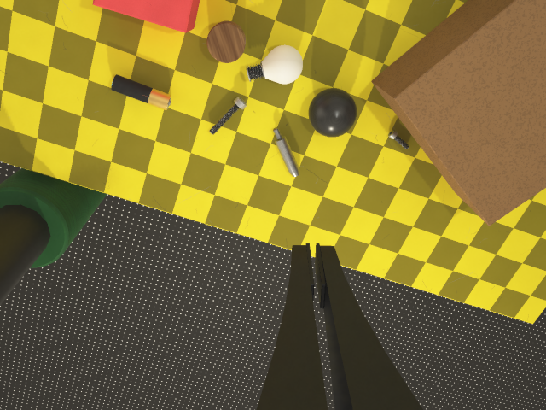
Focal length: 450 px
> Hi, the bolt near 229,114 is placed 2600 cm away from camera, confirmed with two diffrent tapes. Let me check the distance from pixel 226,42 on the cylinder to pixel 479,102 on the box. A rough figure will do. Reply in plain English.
It comes to 20 cm.
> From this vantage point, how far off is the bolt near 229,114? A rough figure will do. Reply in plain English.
2600 cm can't be right. It looks like about 41 cm.
